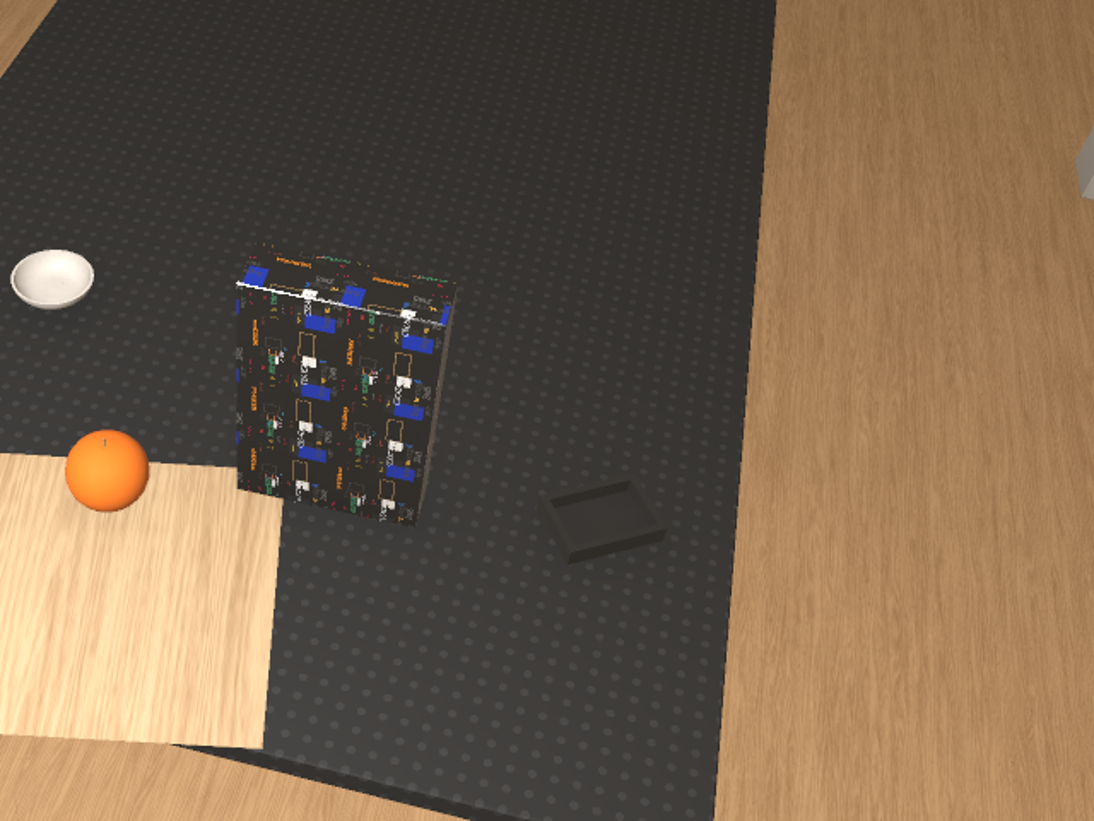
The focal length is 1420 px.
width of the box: 0.6 feet
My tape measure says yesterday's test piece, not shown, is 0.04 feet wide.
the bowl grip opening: 0.3 feet
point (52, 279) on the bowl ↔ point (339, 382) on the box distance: 1.6 feet
